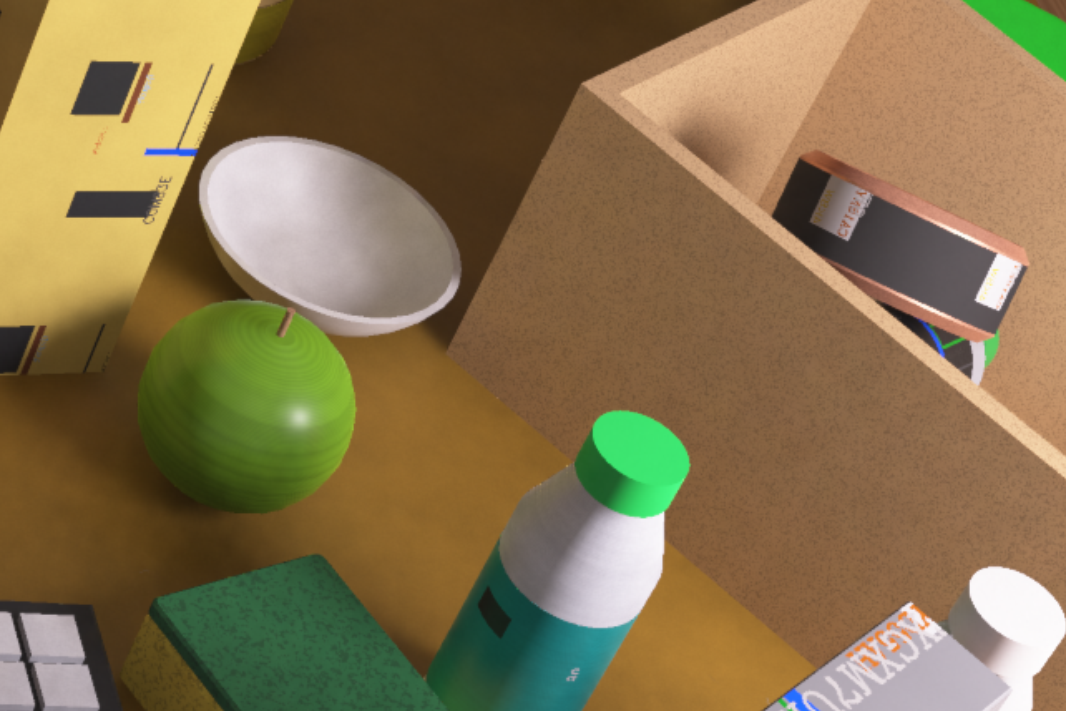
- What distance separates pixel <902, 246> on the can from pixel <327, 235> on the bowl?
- About 20.7 cm
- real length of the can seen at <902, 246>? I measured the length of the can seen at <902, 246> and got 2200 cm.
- I think there's been a mix-up: it looks like 8.3 cm, not 2200 cm.
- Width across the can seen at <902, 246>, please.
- About 3.5 cm
